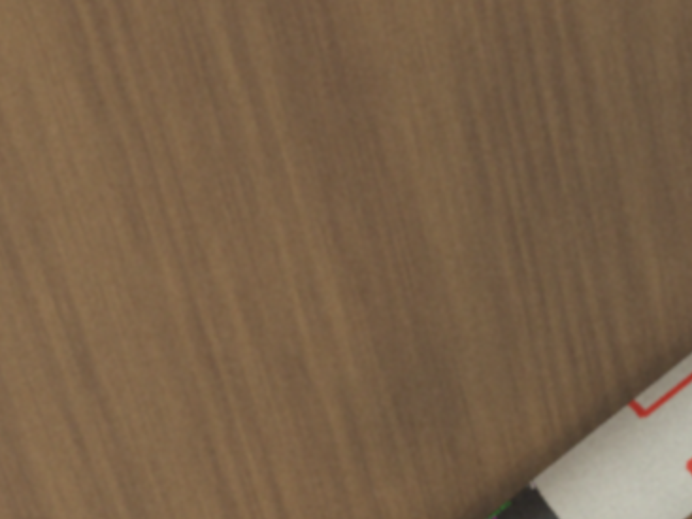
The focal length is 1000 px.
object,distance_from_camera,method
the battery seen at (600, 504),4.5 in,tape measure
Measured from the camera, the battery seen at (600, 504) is 4.5 in away.
